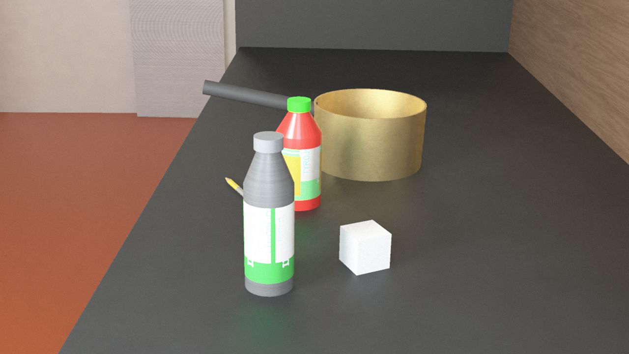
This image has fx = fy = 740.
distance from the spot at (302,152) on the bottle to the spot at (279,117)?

Going straight from the spot at (302,152) on the bottle to the spot at (279,117) covers 434 millimeters.

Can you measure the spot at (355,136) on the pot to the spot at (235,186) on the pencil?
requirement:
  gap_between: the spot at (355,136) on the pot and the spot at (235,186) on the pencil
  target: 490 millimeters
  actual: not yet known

The Euclidean distance from the spot at (355,136) on the pot to the spot at (235,186) on the pencil measures 184 millimeters.

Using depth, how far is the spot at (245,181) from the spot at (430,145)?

The direct distance between the spot at (245,181) and the spot at (430,145) works out to 563 millimeters.

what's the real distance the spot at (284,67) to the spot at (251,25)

Measured in 3D, the distance from the spot at (284,67) to the spot at (251,25) is 265 millimeters.

